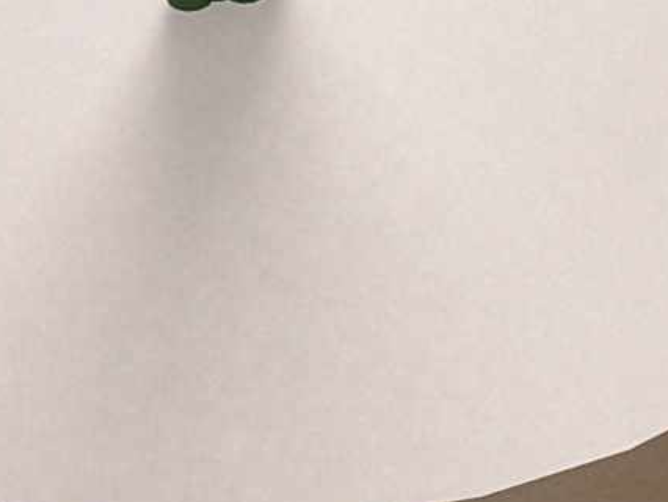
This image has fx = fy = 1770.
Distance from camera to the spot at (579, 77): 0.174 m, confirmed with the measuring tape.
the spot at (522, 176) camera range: 0.163 m.
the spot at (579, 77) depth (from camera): 0.174 m.
